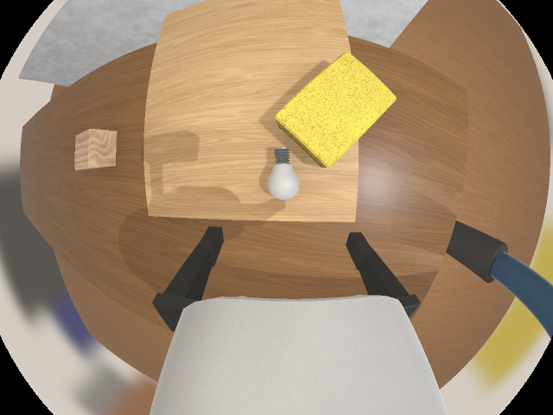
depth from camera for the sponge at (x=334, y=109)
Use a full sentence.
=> Along the camera's viewing axis, the sponge at (x=334, y=109) is 152 millimetres out.
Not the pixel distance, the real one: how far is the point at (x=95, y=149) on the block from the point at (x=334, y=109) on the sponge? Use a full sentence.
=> Between the point at (x=95, y=149) on the block and the point at (x=334, y=109) on the sponge, the distance is 325 millimetres.
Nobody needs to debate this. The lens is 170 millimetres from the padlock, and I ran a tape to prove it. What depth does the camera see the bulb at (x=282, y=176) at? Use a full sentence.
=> The distance between the lens and the bulb at (x=282, y=176) is 179 millimetres.
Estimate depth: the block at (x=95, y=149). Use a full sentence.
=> The distance from the camera to the block at (x=95, y=149) is 181 millimetres.
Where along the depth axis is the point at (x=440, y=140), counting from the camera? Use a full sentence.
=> The point at (x=440, y=140) has a depth from the camera of 176 millimetres.
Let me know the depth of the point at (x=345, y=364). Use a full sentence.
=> Along the camera's viewing axis, the point at (x=345, y=364) is 27 millimetres out.
